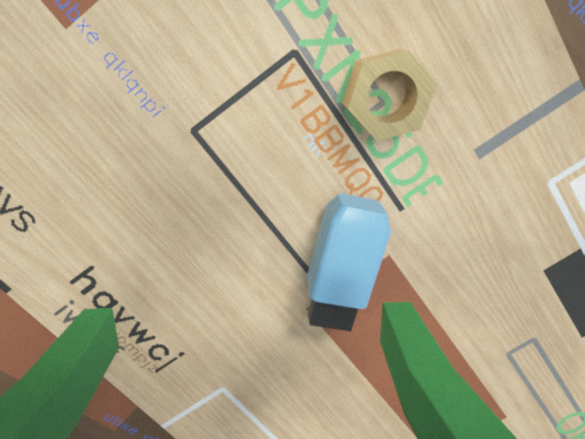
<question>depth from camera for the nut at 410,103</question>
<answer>15.5 centimetres, roughly.</answer>
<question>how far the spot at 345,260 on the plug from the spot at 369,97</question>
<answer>~5.8 centimetres</answer>
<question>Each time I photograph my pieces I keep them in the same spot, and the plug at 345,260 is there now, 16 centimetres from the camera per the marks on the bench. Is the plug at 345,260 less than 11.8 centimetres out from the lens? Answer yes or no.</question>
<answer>no</answer>
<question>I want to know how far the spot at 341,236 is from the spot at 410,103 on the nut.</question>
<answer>Straight line: 5 centimetres.</answer>
